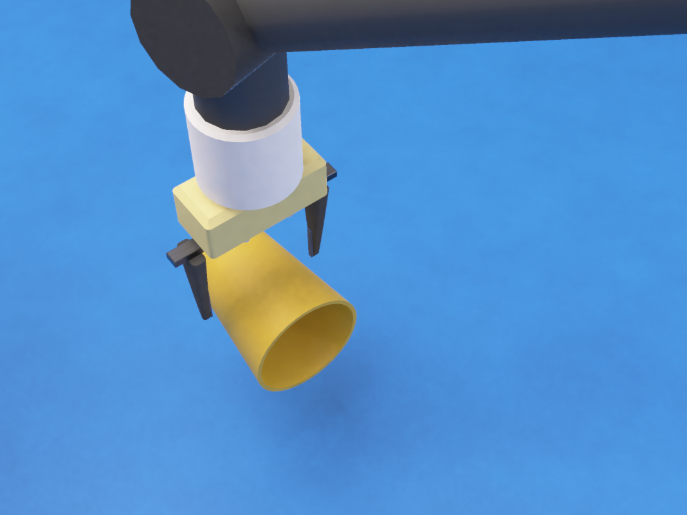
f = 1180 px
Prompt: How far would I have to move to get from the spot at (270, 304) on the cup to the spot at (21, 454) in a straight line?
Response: 260 millimetres.

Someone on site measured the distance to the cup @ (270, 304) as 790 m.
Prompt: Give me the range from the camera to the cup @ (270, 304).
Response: It looks closer to 789 millimetres, so I'd double-check that 790 m.

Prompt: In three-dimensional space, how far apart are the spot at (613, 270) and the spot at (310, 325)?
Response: 305 millimetres.

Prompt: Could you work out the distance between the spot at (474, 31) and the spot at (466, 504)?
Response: 446 millimetres.

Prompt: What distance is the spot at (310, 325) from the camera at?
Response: 857 millimetres.

